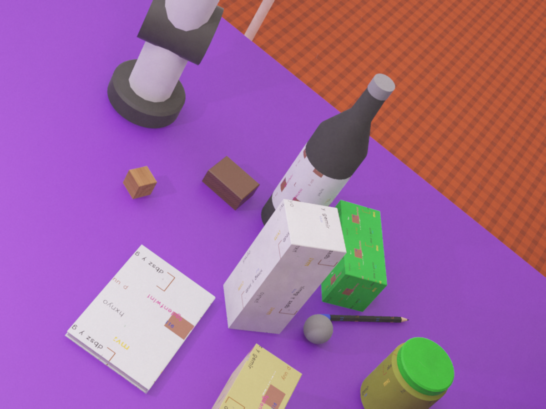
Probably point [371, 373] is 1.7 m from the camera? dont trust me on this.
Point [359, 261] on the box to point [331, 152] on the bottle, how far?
0.17 m.
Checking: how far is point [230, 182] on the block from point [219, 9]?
0.24 m.
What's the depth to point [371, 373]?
1.3 m.
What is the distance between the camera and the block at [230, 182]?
1.41 m.
